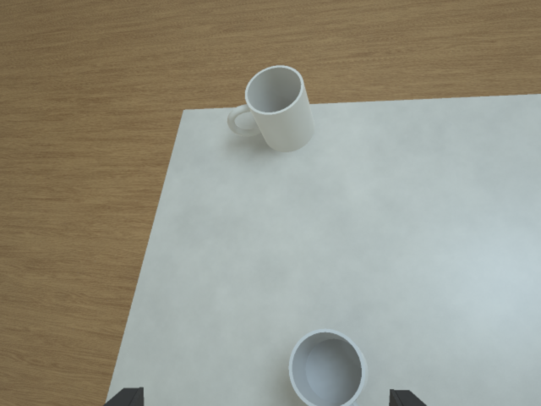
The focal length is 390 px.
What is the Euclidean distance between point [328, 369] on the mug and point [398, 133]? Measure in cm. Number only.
30.1
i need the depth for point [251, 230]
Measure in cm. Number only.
50.6
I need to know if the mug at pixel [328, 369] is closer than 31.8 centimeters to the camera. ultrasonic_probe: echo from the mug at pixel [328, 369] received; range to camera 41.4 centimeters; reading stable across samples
No
